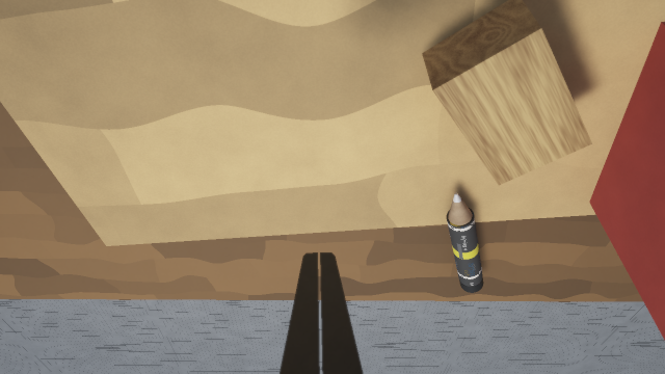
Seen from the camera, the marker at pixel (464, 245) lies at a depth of 26.1 cm.
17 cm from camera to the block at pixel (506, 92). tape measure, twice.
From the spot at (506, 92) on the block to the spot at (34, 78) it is 19.2 cm.
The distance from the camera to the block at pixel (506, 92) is 17 cm.
